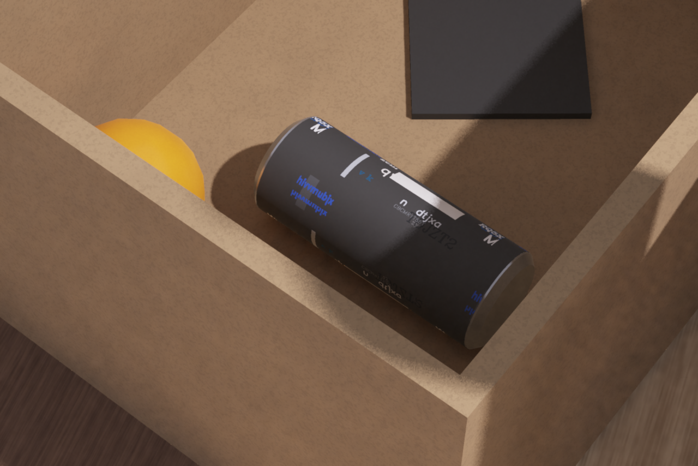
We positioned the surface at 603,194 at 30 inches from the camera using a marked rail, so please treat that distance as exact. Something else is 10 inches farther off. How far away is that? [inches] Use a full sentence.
That would be 40 inches.
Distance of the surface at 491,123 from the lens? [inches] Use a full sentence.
In camera coordinates, the surface at 491,123 has a depth of 30.8 inches.
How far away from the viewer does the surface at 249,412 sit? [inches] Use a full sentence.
Along the camera's viewing axis, the surface at 249,412 is 24.2 inches out.
